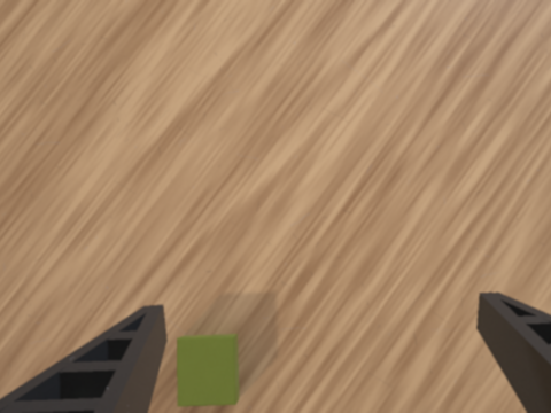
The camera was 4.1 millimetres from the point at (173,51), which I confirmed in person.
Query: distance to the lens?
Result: Roughly 313 millimetres. The 4.1 millimetres figure must have the wrong number or unit.
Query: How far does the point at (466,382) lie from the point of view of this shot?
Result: Around 280 millimetres
